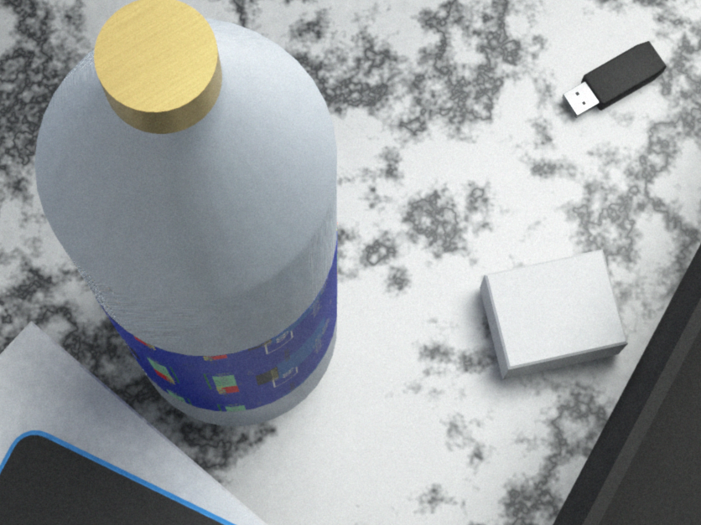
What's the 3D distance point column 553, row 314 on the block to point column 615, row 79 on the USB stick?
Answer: 118 millimetres.
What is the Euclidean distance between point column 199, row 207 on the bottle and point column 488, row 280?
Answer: 263 millimetres.
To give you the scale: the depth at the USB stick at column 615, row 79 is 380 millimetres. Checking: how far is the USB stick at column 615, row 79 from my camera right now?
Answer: 380 millimetres.
